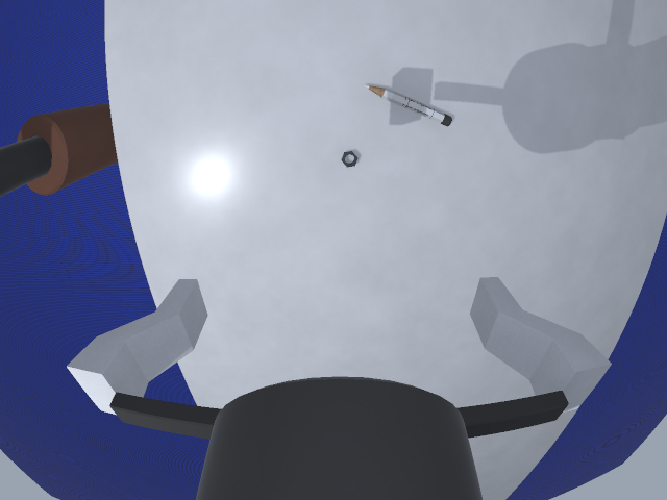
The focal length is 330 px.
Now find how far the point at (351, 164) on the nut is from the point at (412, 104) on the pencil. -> 76mm.
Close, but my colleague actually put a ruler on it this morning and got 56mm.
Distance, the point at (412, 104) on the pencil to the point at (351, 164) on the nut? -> 56mm.
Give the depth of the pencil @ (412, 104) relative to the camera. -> 196mm.
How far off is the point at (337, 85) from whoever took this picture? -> 196mm.
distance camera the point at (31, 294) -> 885mm.
